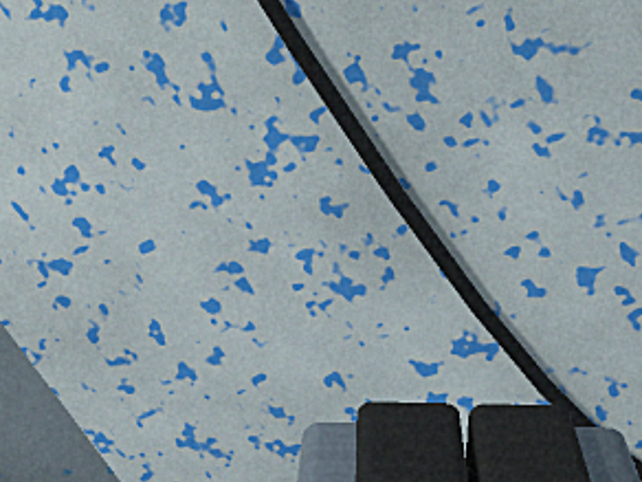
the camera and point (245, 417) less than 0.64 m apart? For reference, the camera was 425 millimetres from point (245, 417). yes
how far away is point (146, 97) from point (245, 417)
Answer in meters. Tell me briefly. Measured point to point, point (245, 417) and point (146, 97) are 0.13 m apart.
